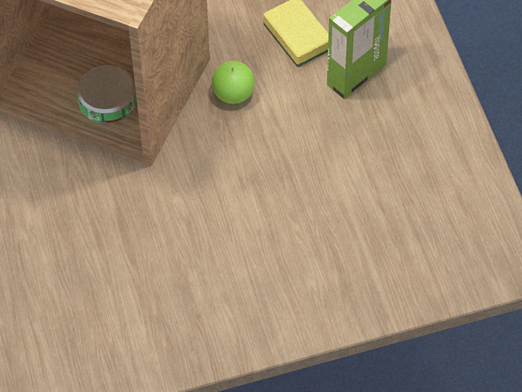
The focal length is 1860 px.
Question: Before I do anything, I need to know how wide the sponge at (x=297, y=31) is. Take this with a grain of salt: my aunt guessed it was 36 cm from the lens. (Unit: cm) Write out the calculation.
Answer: Distance ≈ 277.6 cm
Edges: (279, 45), (315, 17)
Size in pixels = √((315 − 279)² + (45 − 17)²) = 46 px
Physical size = distance × size in pixels / focal length = 277.6 × 46 / 1860 = 6.9 cm
